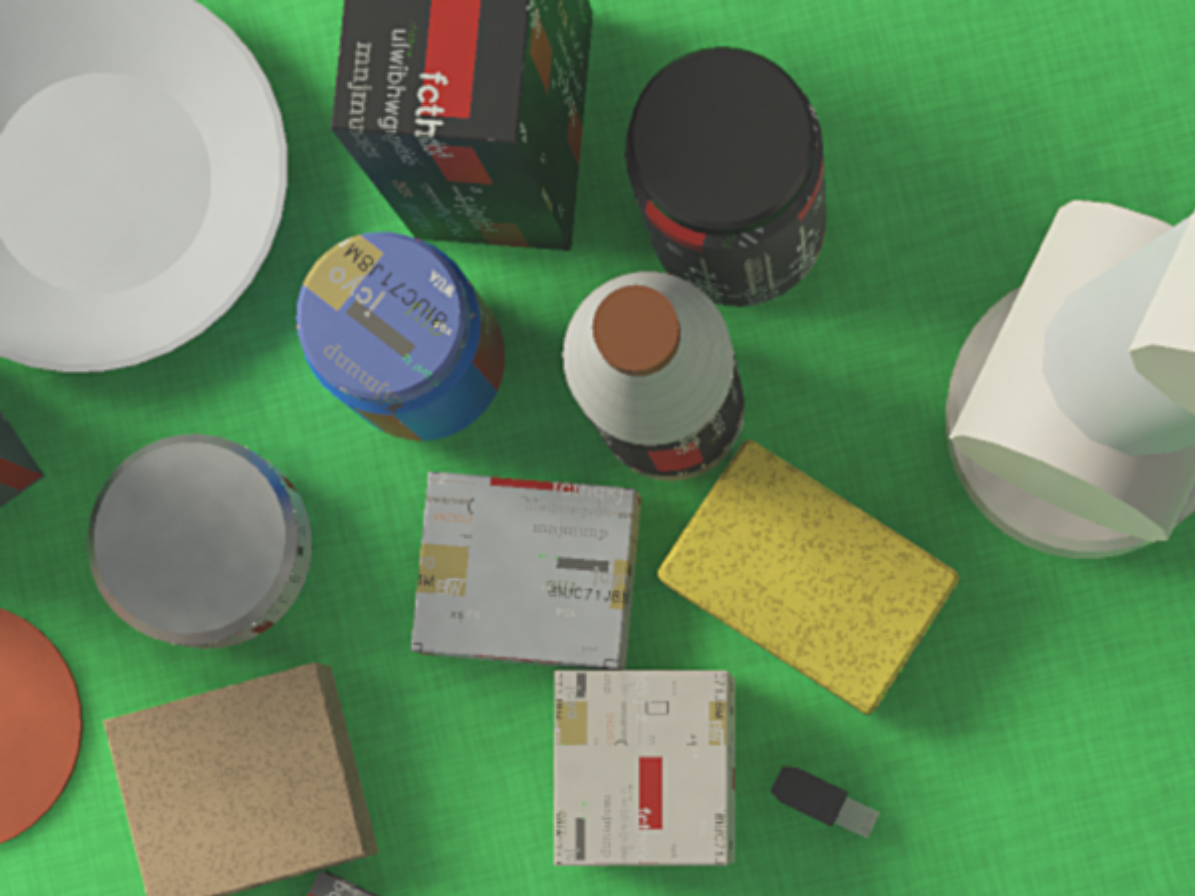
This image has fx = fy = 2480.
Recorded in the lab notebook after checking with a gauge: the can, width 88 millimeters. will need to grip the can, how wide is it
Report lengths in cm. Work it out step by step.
Actual size ~ 8.8 cm (your figure)
Answer: 8.8 cm
